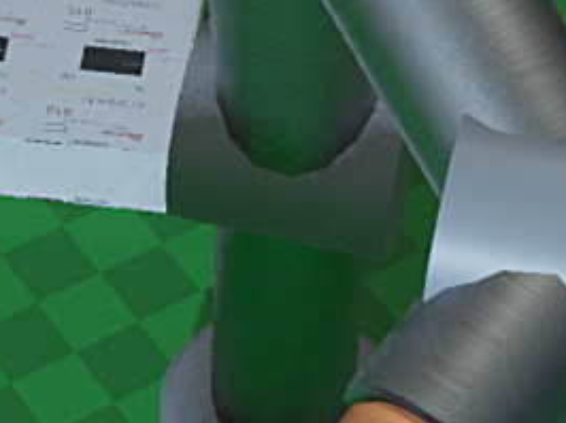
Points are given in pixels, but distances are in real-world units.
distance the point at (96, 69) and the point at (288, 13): Around 337 millimetres
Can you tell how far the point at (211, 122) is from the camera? Around 985 millimetres
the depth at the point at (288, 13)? Around 896 millimetres
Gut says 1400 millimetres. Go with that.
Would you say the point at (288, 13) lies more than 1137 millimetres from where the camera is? No
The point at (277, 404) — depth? Around 1083 millimetres
